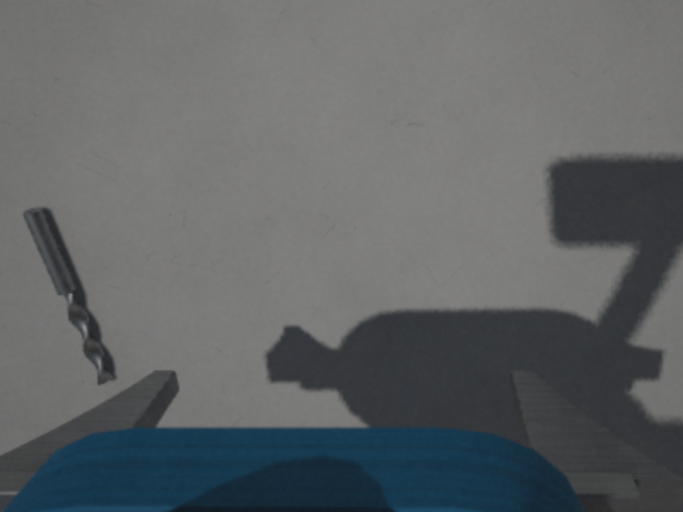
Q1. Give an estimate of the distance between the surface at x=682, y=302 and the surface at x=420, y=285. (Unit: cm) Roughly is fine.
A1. 10

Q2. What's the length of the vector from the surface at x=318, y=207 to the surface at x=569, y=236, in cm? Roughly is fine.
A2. 9

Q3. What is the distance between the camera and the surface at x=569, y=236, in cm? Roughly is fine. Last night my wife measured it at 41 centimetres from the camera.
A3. 41

